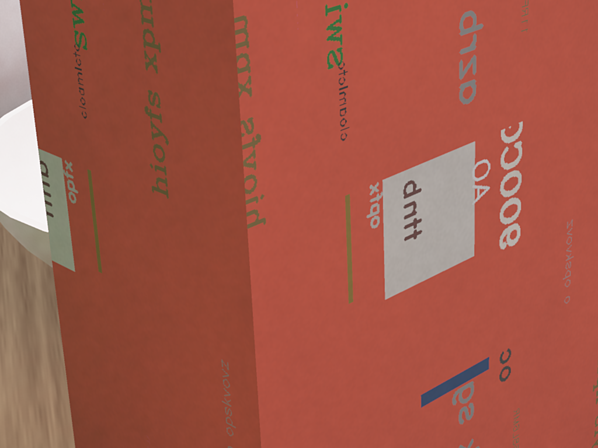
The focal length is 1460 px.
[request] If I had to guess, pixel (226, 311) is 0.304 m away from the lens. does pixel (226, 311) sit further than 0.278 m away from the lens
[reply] no
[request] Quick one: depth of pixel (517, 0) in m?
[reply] The depth is 0.248 m.
